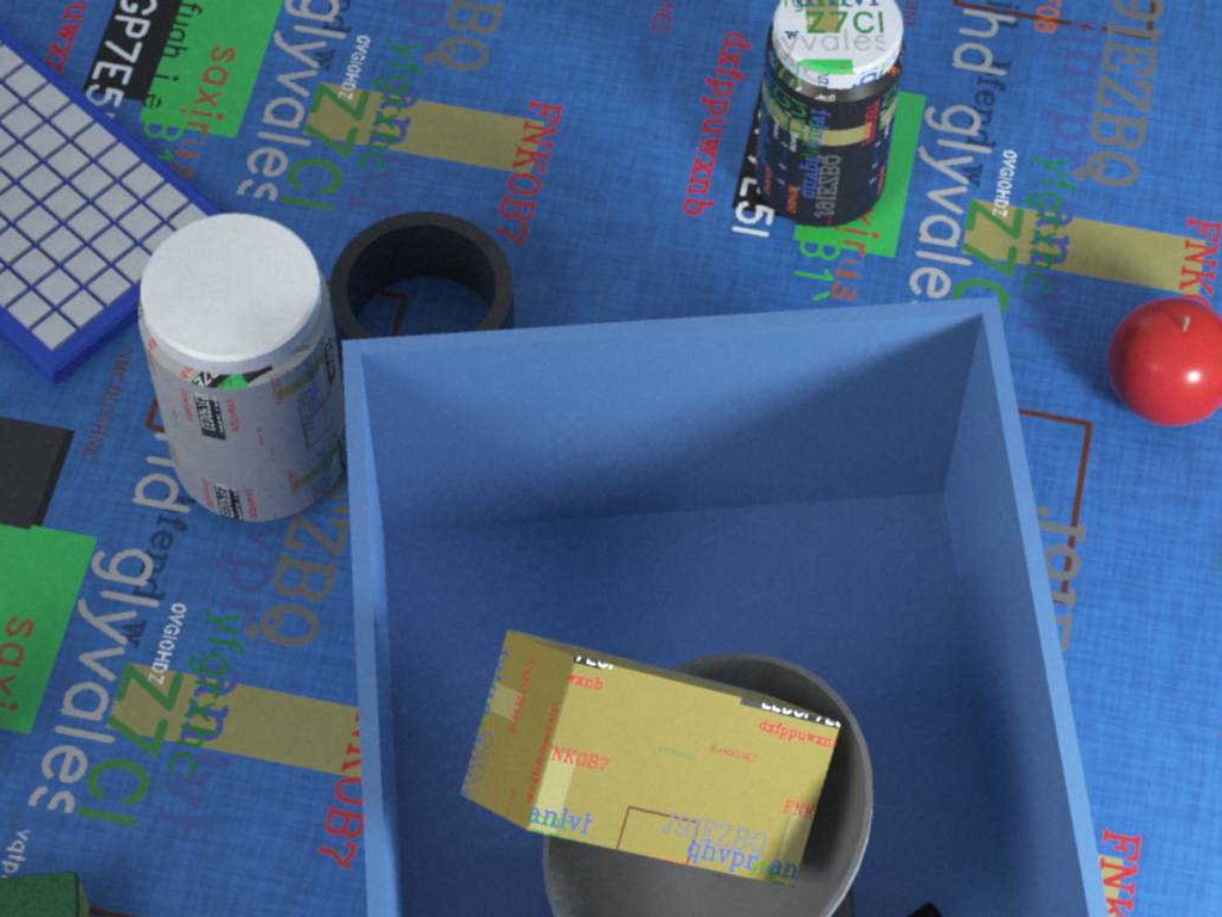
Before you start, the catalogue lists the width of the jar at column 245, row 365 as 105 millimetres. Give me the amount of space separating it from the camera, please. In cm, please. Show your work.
Real span = 10.5 cm, as given
Edges: (156, 389), (335, 344)
Apparent span = sqrt((335 - 156)^2 + (389 - 344)^2) = 185 px
Focal length: about 2870 px
Distance = focal length * real span / apparent span = 2870 * 10.5 / 185 = 162.9 cm
